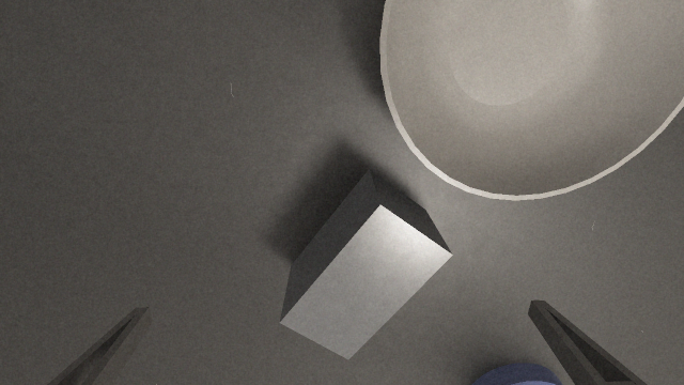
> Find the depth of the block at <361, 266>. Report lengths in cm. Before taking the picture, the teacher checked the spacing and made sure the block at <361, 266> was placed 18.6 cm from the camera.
18.6 cm
